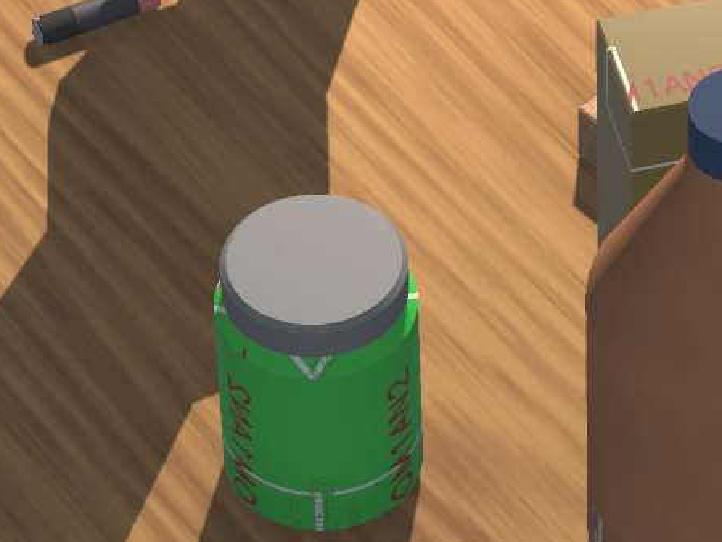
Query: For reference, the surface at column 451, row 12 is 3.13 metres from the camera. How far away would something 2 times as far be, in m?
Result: It works out to 6.26 metres.
